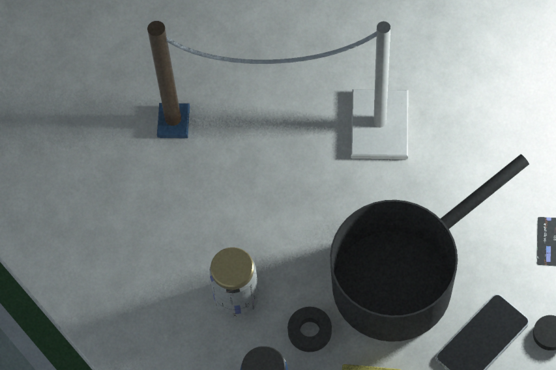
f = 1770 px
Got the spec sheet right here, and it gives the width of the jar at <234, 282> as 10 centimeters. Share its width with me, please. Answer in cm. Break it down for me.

True span = 10.0 cm (as stated)
Answer: 10.0 cm
